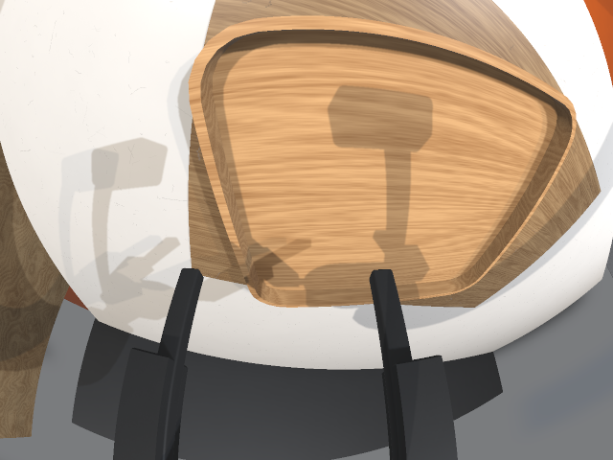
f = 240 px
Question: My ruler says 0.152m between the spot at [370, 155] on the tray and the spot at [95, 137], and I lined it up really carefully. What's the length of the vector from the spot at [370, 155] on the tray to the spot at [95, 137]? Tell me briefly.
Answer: Going straight from the spot at [370, 155] on the tray to the spot at [95, 137] covers 0.152m.

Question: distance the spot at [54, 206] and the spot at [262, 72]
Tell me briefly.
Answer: The distance from the spot at [54, 206] to the spot at [262, 72] is 0.209m.

